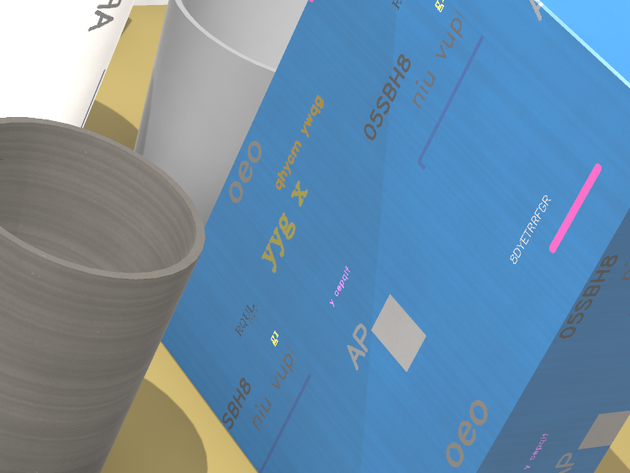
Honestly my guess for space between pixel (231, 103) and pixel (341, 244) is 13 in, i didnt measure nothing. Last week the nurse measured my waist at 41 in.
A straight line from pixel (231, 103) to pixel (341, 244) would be 6 in long.
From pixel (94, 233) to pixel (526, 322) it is 6 in.
